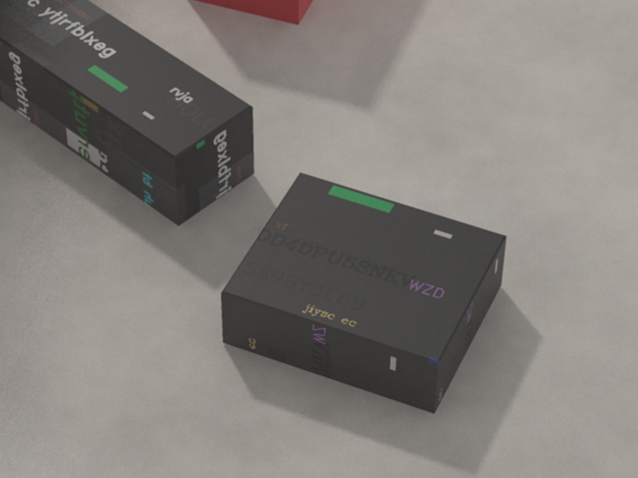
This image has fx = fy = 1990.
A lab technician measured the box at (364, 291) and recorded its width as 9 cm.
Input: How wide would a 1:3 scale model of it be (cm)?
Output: 3 cm
